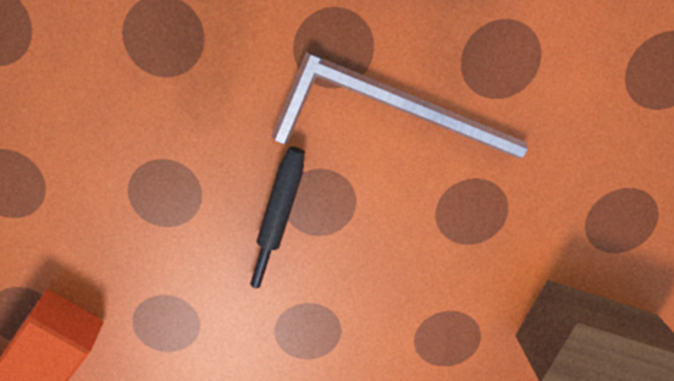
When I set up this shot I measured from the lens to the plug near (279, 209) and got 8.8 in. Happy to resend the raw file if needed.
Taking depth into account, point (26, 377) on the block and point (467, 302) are 6.4 in apart.
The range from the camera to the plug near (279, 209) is 8.8 in.
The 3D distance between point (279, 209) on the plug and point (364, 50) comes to 2.3 in.
